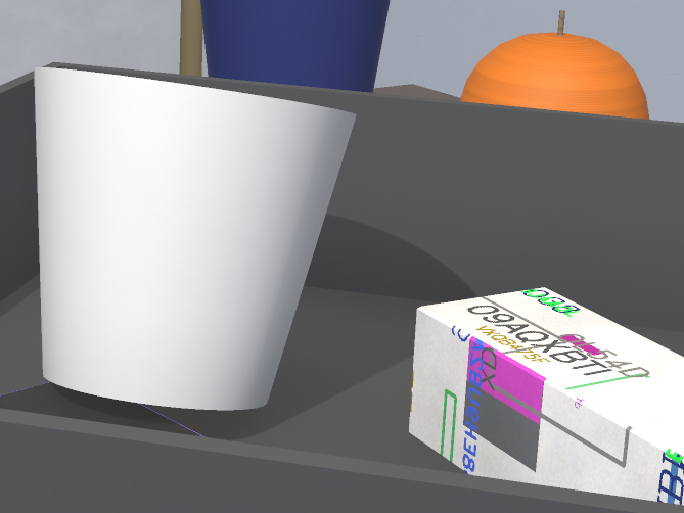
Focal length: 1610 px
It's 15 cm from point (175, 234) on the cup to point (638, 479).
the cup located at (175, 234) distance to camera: 47 cm.
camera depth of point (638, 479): 42 cm.
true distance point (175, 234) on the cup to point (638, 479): 15 cm.
